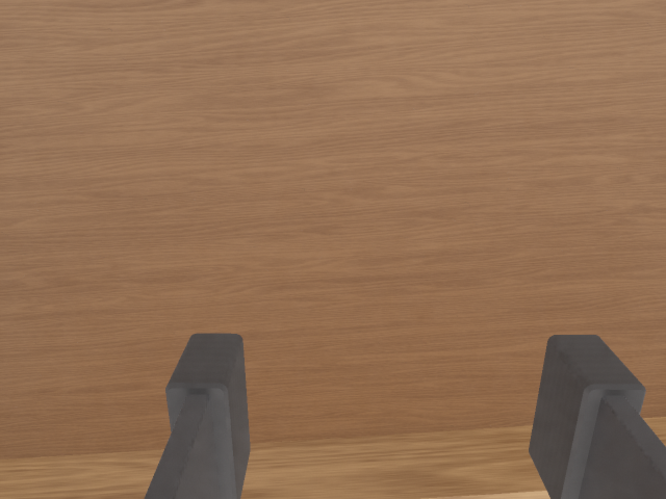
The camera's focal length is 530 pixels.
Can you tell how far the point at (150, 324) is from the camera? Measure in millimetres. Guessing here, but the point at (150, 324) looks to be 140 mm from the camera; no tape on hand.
1006 mm
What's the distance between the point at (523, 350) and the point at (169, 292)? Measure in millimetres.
696 mm
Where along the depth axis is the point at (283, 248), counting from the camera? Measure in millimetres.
950 mm
